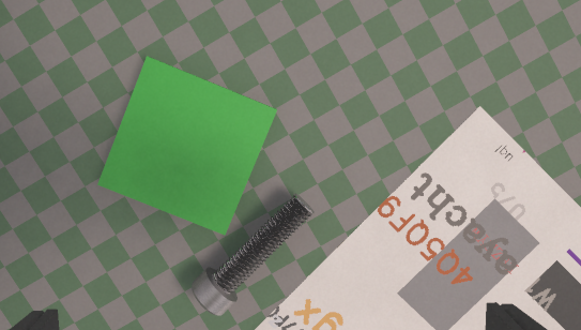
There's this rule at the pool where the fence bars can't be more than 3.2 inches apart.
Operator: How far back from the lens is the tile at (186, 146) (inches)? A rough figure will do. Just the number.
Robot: 7
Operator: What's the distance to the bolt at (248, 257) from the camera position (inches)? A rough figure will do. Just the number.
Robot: 7
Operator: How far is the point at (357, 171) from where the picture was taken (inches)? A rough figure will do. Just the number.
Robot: 8
